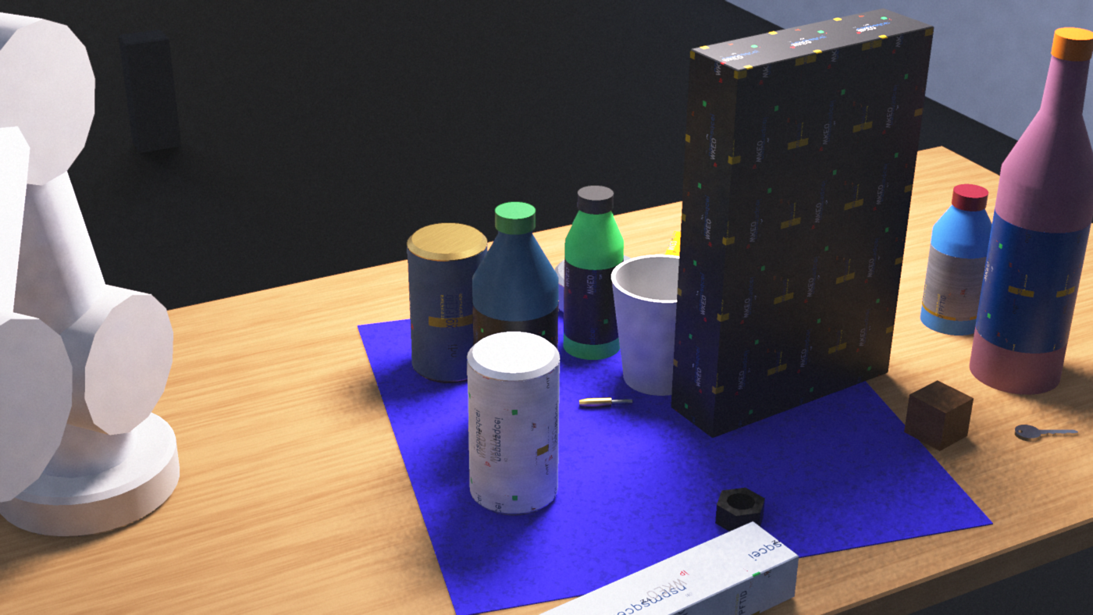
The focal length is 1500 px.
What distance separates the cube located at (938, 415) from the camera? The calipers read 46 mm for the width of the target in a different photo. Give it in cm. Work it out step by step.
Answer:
True size ≈ 5.3 cm
Edges: (909, 401), (967, 430)
Size in pixels = √((967 - 909)² + (430 - 401)²) = 65 px
Distance = focal length · true size / size in pixels = 1500 · 5.3 / 65 = 122.3 cm
